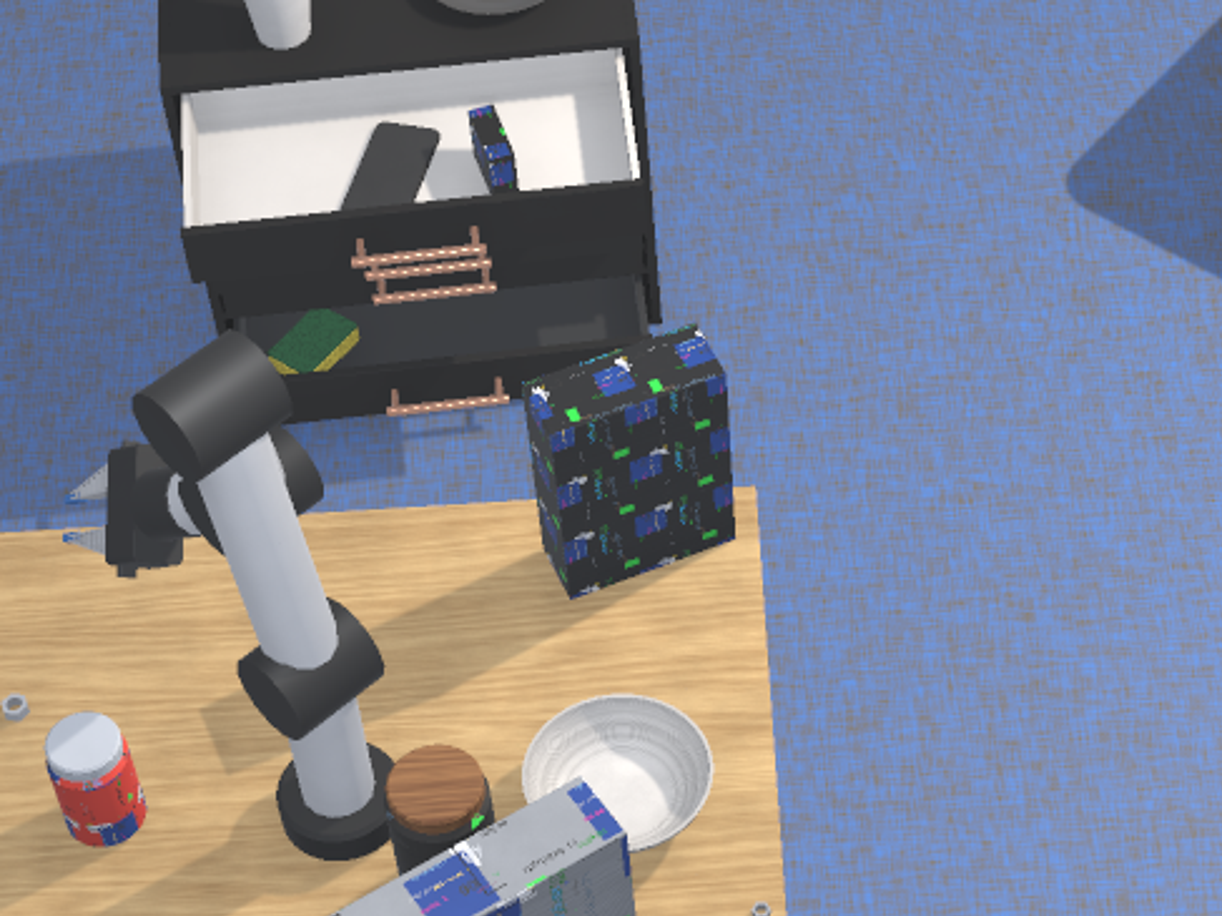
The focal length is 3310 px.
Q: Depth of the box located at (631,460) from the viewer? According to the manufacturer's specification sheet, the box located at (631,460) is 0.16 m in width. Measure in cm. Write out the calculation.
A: True size ≈ 16.0 cm (from the question)
Opposite edges: (537, 494), (729, 427)
Size in pixels = √((729 - 537)² + (494 - 427)²) = 203 px
Depth = focal length · true size / size in pixels = 3310 · 16.0 / 203 = 260.9 cm
